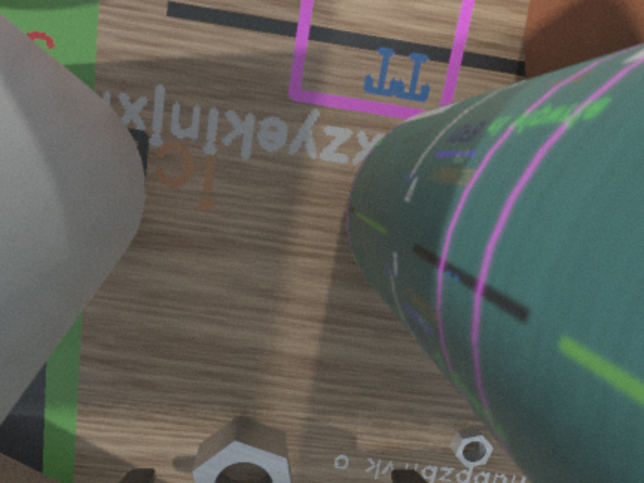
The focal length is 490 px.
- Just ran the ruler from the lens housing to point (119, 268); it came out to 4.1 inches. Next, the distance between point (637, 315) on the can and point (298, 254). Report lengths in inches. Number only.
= 3.4
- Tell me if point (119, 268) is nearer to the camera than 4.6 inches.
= Yes.
